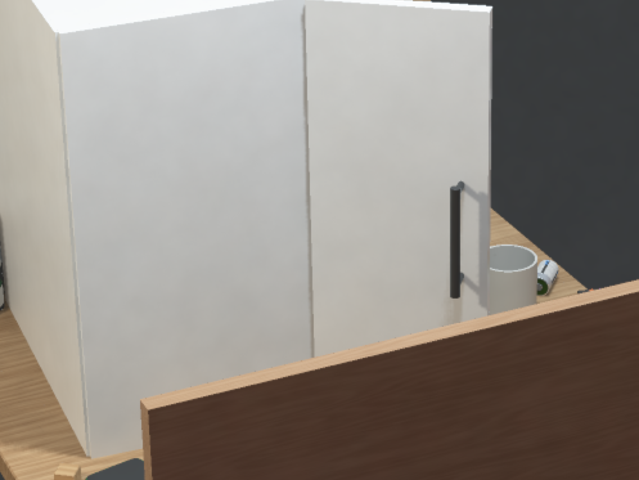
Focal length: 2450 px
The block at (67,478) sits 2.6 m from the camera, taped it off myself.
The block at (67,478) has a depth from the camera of 2.6 m.
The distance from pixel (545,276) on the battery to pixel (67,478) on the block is 0.69 m.
